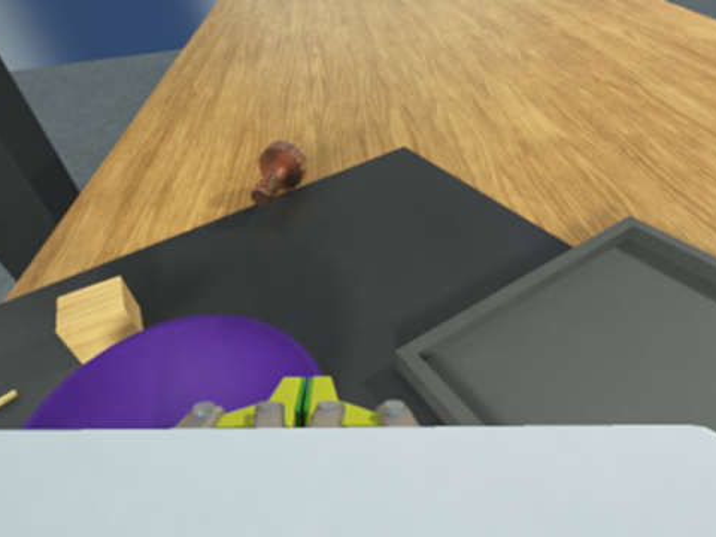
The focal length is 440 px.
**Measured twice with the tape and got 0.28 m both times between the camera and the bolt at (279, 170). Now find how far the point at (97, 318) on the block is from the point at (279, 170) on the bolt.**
0.139 m

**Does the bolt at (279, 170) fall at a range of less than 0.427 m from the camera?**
Yes

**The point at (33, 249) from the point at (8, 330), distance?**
1.203 m

